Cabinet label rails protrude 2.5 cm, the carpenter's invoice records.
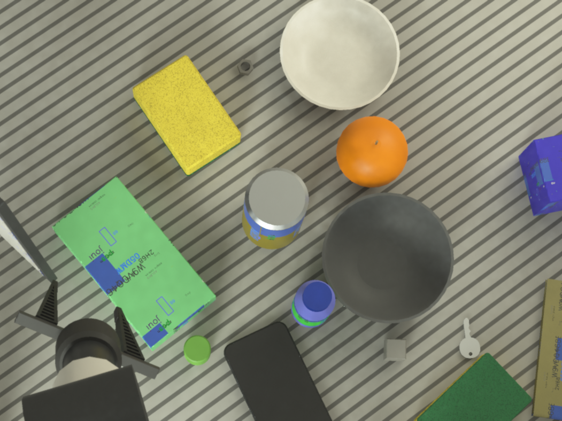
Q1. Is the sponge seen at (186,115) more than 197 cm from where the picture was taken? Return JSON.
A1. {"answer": false}

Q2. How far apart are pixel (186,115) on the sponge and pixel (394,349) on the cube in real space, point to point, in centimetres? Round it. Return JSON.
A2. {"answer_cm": 34}

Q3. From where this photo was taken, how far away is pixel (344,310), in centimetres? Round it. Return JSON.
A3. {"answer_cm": 152}

